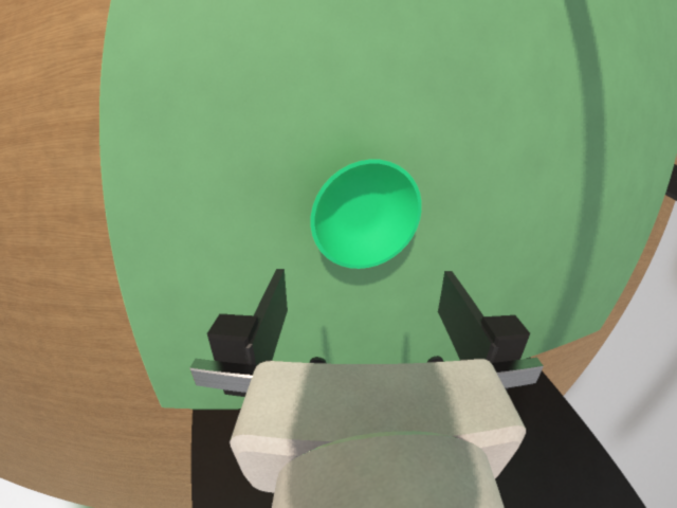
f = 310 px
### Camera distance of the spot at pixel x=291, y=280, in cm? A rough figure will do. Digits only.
26

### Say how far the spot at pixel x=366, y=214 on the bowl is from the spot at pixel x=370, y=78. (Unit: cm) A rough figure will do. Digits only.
11

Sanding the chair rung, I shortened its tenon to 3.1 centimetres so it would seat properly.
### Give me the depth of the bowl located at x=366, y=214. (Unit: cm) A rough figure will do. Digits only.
24

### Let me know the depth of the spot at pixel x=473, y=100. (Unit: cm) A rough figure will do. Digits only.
22

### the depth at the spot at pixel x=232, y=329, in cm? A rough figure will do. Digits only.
9

